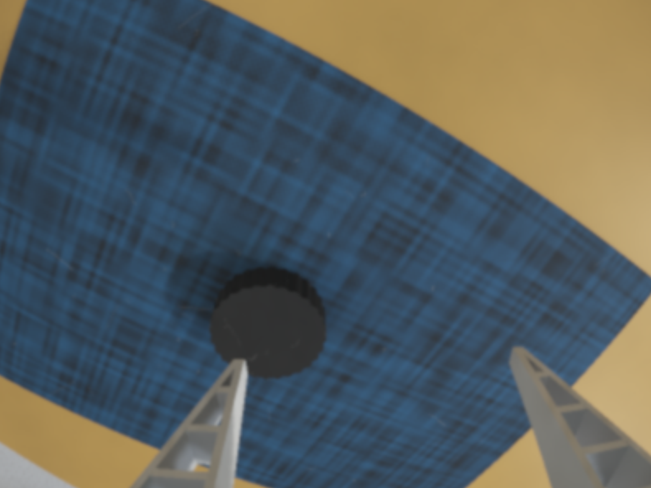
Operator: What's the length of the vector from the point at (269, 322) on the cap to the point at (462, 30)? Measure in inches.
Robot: 5.6 inches.
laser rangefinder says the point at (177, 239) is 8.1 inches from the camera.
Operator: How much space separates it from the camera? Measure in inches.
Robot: 8.1 inches.
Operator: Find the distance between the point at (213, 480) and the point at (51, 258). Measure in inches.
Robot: 6.2 inches.
